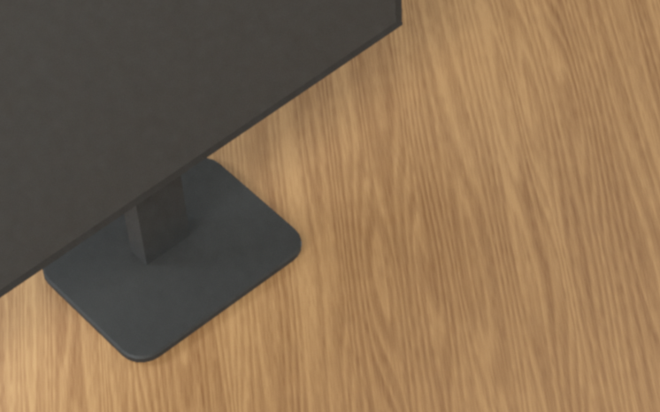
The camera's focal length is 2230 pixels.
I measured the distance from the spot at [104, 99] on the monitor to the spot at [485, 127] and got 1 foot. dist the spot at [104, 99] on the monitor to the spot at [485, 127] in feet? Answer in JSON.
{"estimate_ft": 1}
